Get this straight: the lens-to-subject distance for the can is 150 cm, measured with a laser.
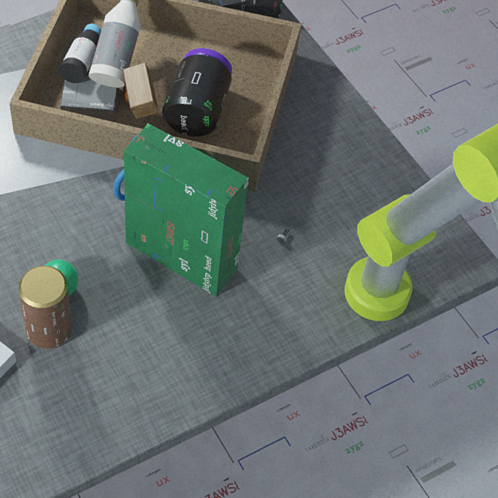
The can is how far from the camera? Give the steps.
Distance = 150.0 cm, as given
No estimate is needed, so the answer is 150.0 cm.
